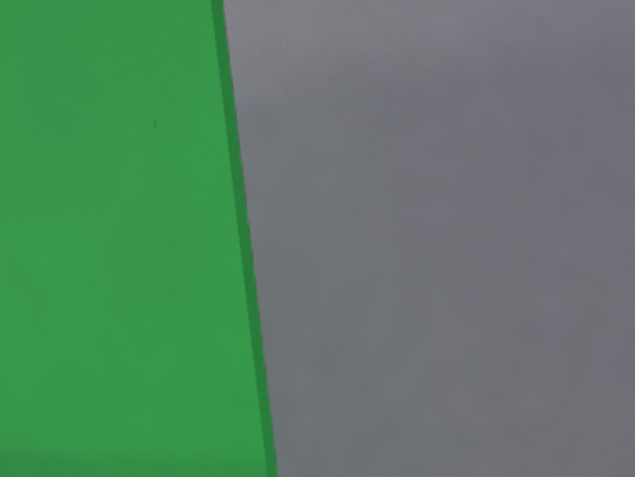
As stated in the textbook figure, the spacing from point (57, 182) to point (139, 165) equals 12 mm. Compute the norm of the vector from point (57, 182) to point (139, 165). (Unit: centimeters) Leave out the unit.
1.2
